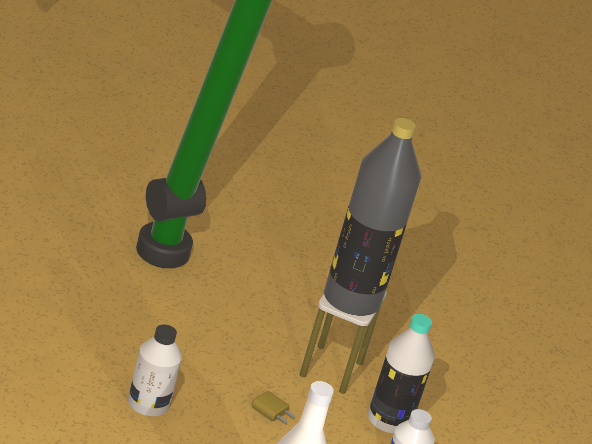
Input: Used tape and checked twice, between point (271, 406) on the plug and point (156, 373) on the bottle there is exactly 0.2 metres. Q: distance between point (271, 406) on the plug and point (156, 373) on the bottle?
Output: 0.2 metres.
